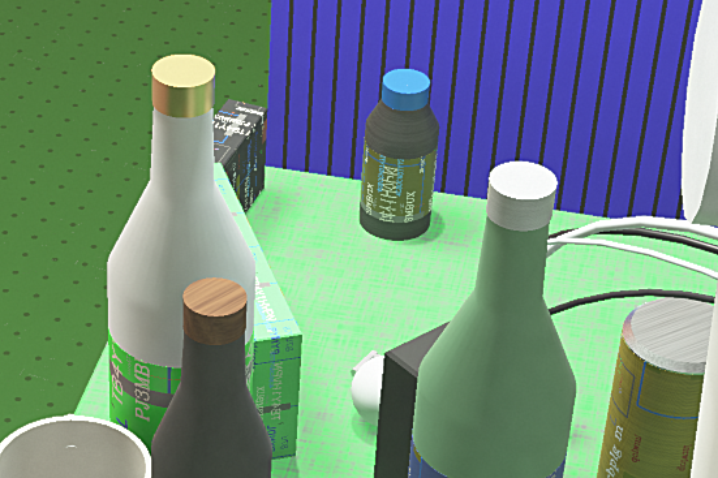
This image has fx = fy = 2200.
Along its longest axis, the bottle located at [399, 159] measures 0.12 m.
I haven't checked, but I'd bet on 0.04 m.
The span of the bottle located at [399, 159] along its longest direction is 0.12 m.
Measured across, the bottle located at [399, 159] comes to 0.05 m.
